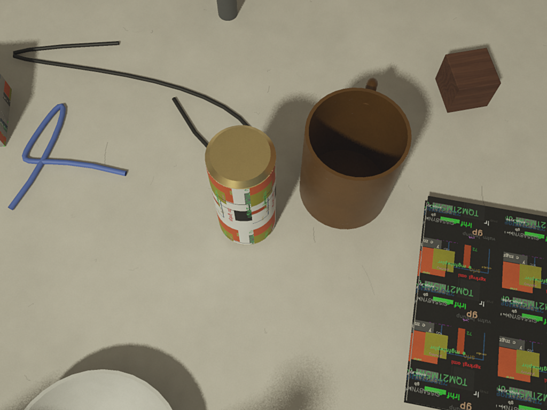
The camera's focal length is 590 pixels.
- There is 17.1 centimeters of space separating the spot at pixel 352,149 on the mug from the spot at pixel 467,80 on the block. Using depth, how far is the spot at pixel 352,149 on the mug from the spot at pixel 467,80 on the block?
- 17.1 centimeters
